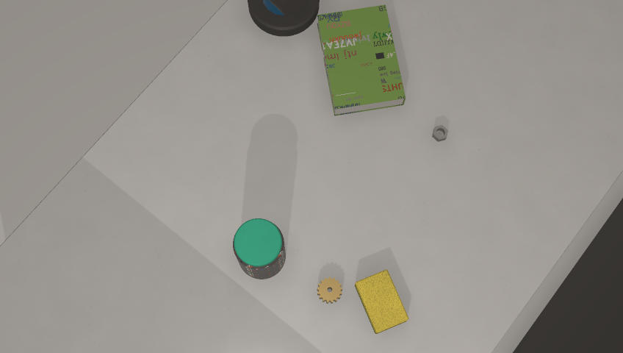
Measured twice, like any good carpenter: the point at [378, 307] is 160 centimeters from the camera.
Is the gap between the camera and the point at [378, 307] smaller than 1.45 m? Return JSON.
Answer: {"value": false}
